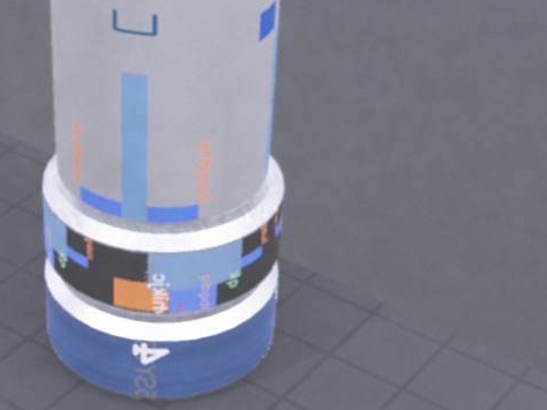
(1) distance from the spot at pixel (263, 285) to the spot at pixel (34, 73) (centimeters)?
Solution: 187.2 cm
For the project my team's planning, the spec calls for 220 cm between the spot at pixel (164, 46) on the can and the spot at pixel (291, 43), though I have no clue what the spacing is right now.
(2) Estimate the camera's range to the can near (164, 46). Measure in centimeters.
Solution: 46.3 cm
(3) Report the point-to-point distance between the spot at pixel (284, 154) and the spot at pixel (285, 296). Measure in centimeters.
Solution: 161.7 cm
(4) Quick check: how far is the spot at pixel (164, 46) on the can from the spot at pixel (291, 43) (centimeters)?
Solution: 203.1 cm
